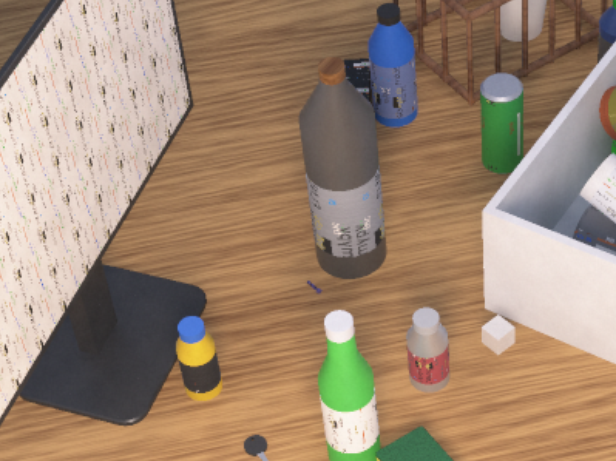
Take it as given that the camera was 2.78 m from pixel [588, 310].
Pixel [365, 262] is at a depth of 2.99 m.
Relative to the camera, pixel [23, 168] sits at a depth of 2.52 m.
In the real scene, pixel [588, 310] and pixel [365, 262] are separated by 0.41 m, point to point.
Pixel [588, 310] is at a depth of 2.78 m.
